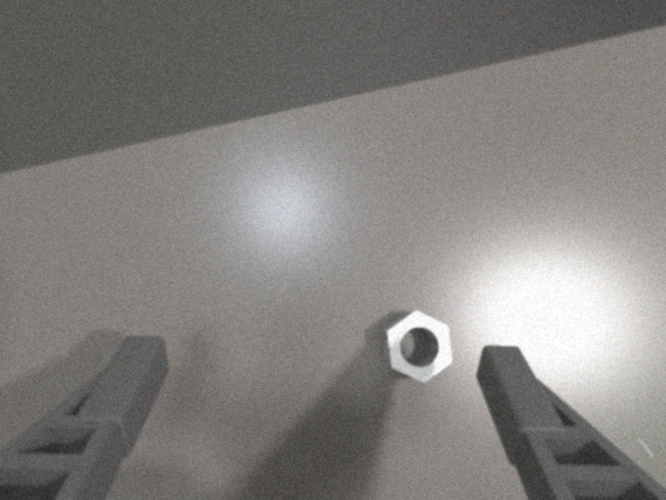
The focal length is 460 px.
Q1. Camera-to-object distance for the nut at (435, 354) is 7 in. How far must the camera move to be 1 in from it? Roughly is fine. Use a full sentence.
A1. It works out to 6 in.

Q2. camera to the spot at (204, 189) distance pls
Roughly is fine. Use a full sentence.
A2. The depth of the spot at (204, 189) is 7 in.

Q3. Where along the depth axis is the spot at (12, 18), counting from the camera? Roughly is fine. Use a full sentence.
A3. The spot at (12, 18) sits 39 in from the camera.

